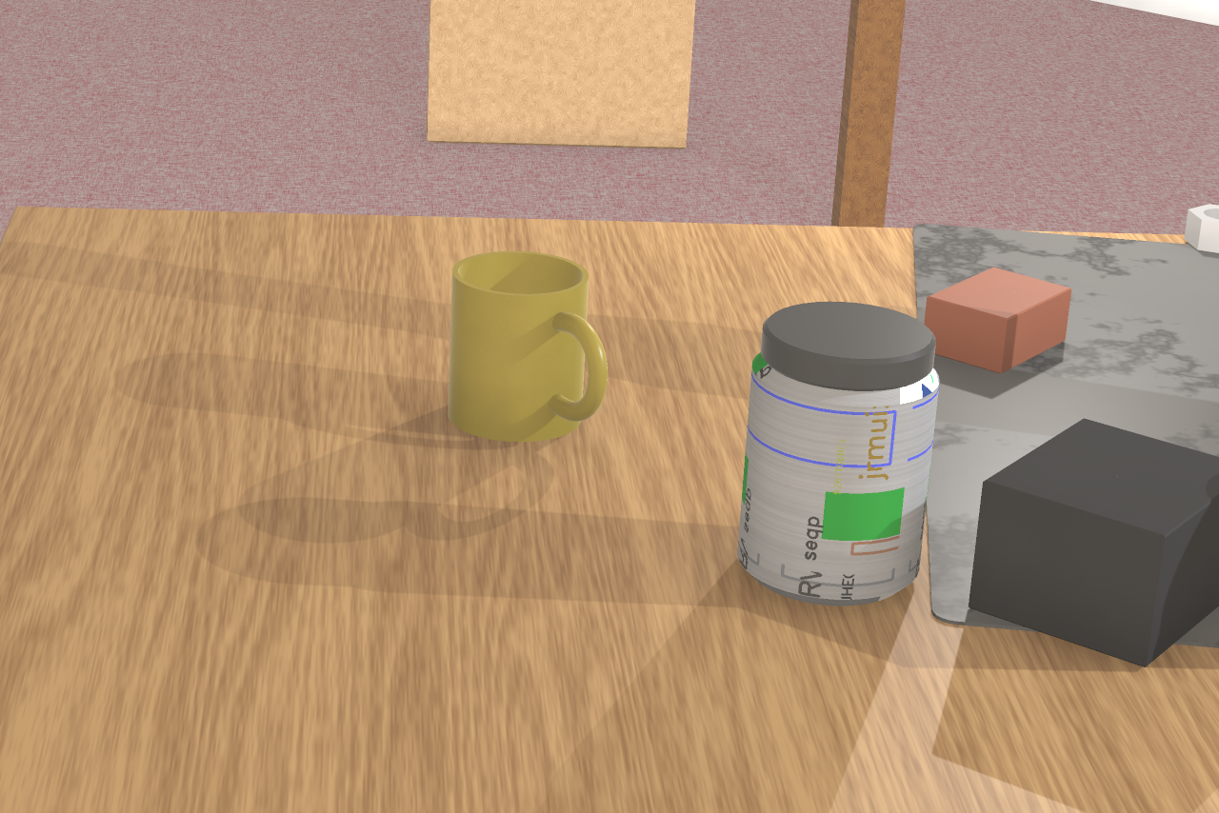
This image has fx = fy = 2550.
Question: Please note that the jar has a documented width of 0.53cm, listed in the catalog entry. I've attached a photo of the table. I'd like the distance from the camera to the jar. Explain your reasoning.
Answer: 0.53cm can't be right, so I'll go by the picture.
Physical size: about 8.2 cm
Edge pixels: (745, 446), (930, 461)
Size in pixels = sqrt((930 - 745)^2 + (461 - 446)^2) = 186 px
Distance = focal length * physical size / size in pixels = 2550 * 8.2 / 186 = 112.4 cm
